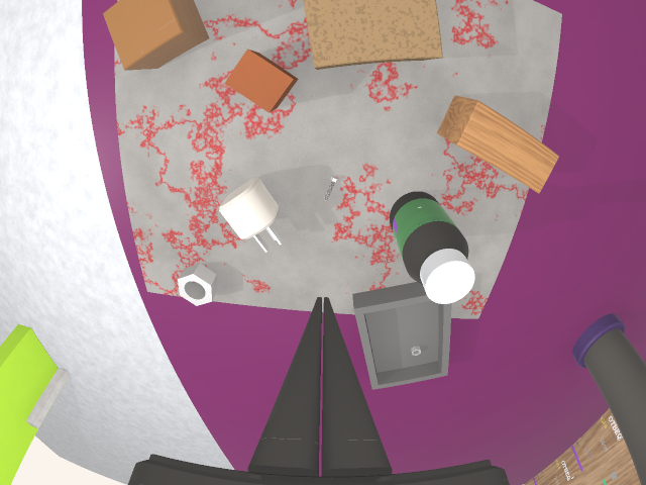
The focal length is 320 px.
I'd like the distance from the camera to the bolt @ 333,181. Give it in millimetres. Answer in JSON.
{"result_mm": 226}

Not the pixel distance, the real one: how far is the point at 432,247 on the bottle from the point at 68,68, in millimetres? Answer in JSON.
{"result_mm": 1188}

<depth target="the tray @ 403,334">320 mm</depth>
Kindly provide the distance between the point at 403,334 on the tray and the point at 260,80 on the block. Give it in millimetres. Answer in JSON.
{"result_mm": 274}

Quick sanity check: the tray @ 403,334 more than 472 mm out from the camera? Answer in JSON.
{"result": false}

